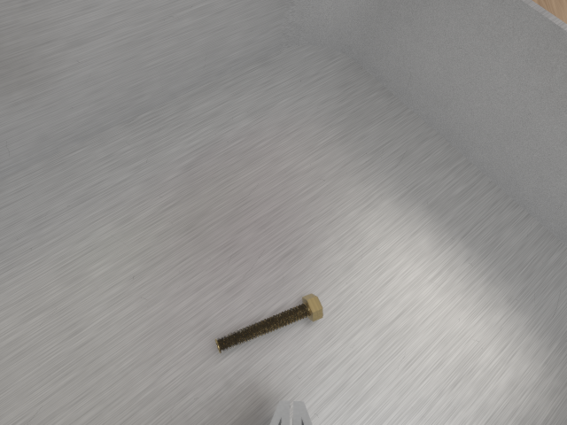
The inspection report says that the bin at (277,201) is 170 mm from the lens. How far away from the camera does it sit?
170 mm

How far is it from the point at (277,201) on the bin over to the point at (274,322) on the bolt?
54 mm

